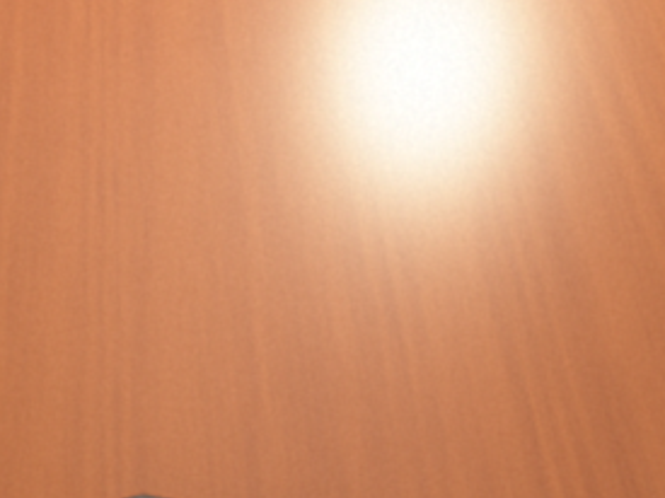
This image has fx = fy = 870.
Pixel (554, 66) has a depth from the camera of 298 mm.
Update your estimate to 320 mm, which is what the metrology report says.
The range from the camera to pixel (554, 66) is 320 mm.
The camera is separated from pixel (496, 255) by 284 mm.
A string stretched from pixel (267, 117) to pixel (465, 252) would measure 88 mm.
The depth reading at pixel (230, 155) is 308 mm.
